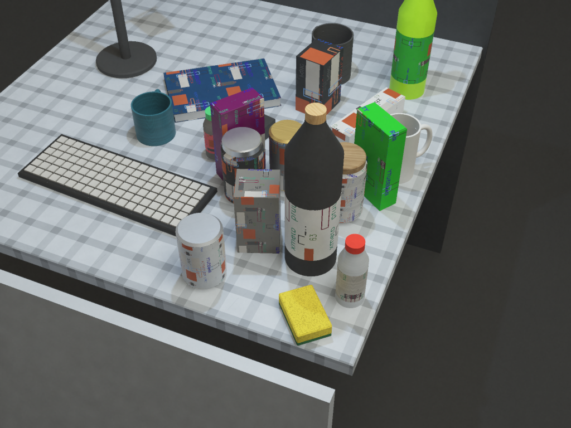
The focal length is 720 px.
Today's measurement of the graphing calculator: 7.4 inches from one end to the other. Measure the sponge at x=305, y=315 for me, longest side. Approx. 3.6 inches.
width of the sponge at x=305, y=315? Approx. 2.4 inches.
